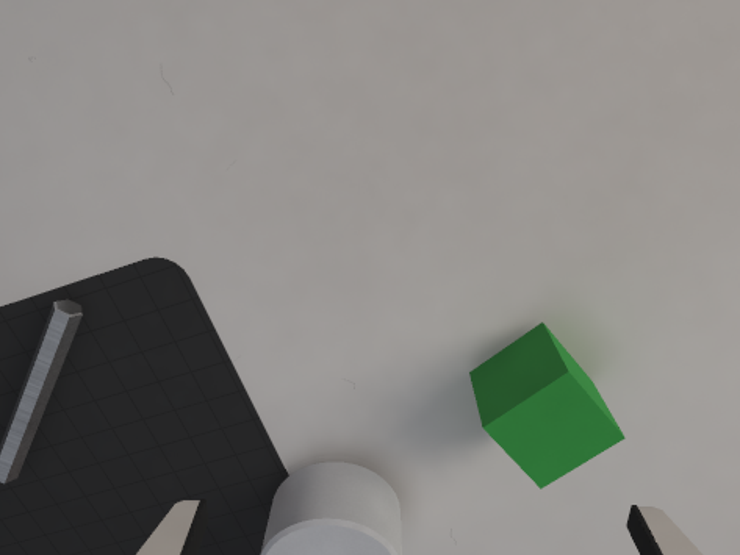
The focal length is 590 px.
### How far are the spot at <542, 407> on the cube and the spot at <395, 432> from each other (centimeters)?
~6.1 centimetres

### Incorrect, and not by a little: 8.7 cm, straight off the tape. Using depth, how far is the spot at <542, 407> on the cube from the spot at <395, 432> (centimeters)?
8.7 centimetres

